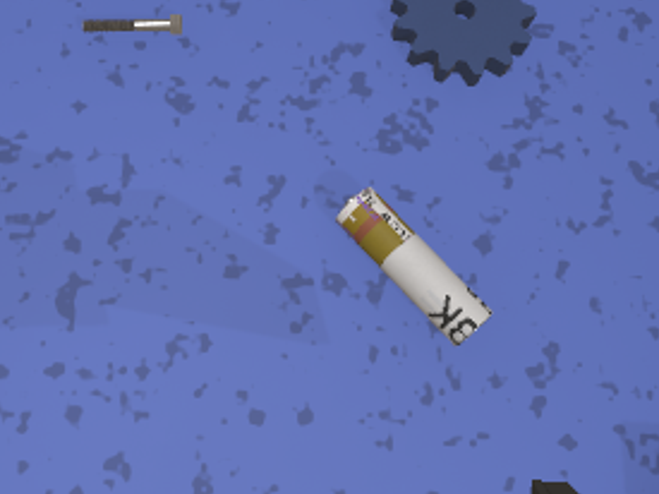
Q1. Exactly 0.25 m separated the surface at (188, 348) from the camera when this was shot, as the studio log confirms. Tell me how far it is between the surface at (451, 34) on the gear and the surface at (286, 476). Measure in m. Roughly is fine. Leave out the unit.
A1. 0.14

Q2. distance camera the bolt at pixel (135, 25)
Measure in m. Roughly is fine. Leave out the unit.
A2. 0.27

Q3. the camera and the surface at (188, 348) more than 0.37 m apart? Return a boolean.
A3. False

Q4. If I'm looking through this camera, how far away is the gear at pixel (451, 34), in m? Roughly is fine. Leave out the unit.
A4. 0.28

